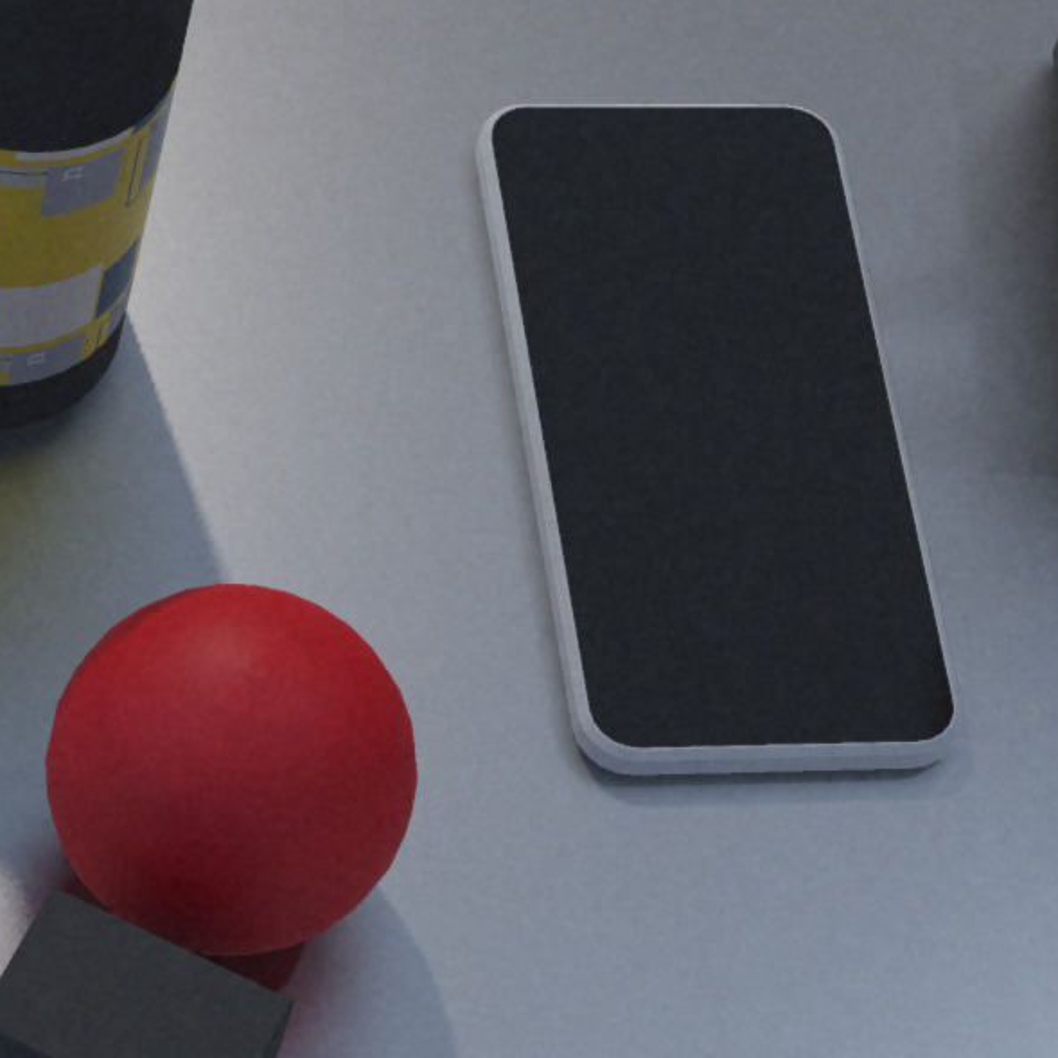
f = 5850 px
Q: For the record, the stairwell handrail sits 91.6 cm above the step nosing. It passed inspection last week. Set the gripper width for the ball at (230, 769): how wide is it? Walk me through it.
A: Depth ~ 103.7 cm
Edge pixels: (101, 900), (362, 638)
Size in pixels = sqrt((362 - 101)**2 + (900 - 638)**2) = 370 px
Physical size = depth * size in pixels / focal length = 103.7 * 370 / 5850 = 6.6 cm
